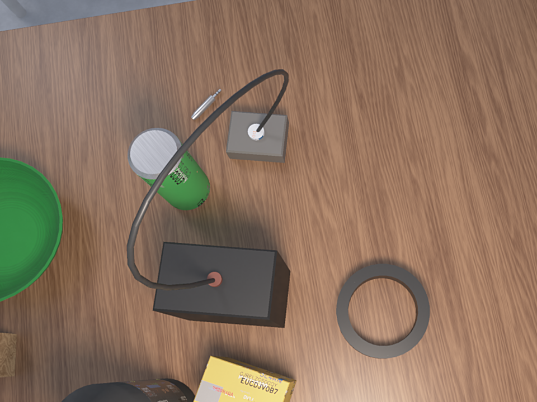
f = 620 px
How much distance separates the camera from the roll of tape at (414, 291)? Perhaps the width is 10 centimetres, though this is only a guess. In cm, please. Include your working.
Real span ≈ 10.1 cm
Edges: (336, 311), (429, 311)
Span in the image = 429 - 336 = 93 px
Depth = focal length × real span / span in the image = 620 × 10.1 / 93 = 67.3 cm
